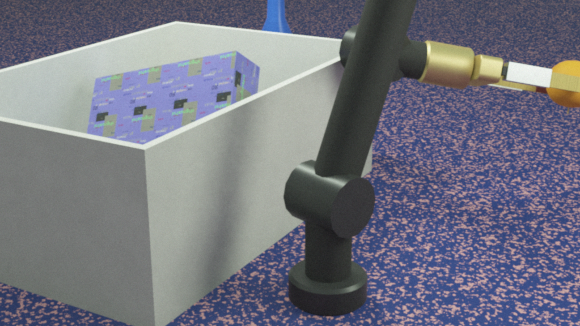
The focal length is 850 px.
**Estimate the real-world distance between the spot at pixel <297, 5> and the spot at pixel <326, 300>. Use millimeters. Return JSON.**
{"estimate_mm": 2156}

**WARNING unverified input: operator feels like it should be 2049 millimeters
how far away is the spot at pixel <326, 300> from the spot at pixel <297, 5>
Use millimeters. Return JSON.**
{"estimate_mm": 2156}

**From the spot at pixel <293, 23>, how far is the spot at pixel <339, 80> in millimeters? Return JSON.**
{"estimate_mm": 1463}

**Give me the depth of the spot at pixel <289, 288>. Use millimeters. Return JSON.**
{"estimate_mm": 1018}

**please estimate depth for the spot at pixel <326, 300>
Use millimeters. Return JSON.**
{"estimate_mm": 983}

